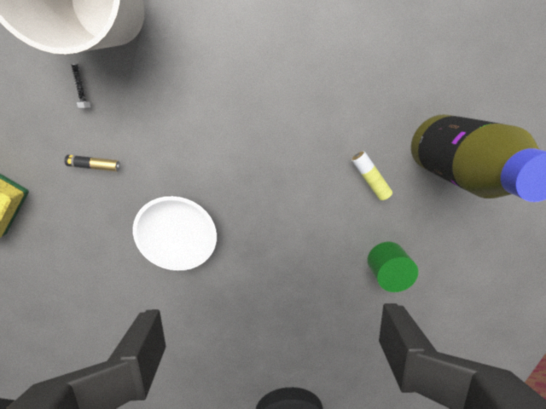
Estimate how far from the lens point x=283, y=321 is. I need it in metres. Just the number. 0.364
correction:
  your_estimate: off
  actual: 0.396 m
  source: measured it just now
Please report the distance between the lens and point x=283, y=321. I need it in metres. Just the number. 0.396
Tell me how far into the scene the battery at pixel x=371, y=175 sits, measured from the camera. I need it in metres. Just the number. 0.315
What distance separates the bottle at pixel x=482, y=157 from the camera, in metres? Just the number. 0.226
